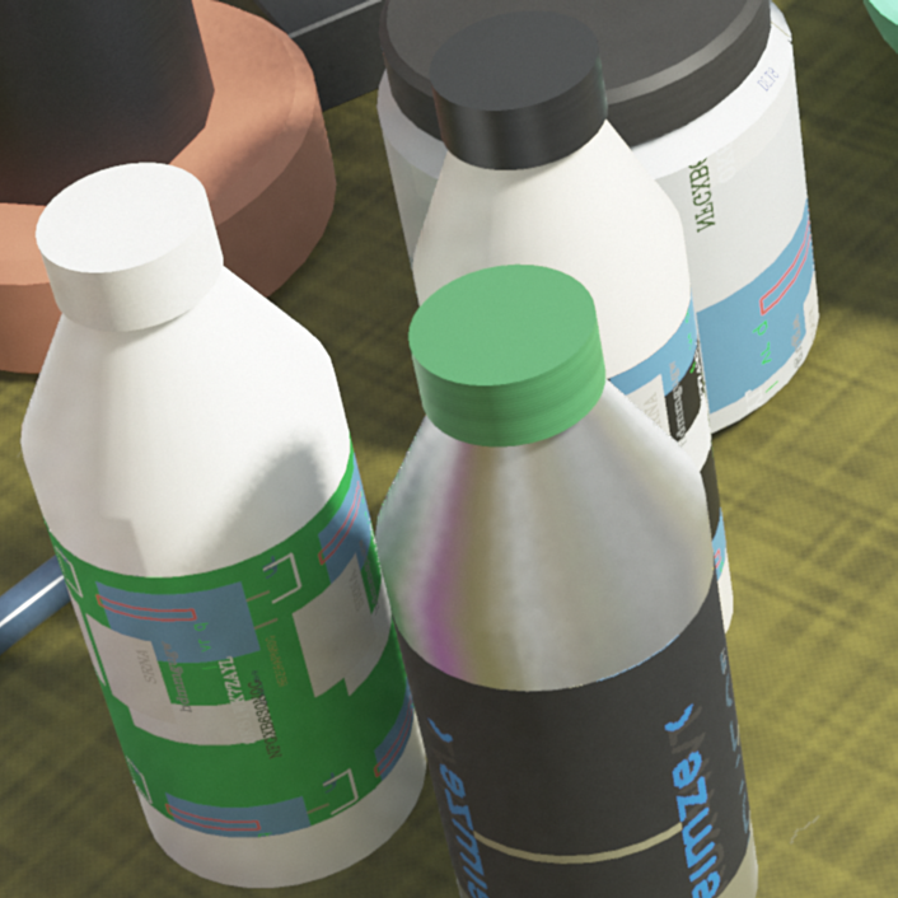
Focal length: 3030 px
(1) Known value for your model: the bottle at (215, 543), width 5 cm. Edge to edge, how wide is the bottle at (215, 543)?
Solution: 5 cm
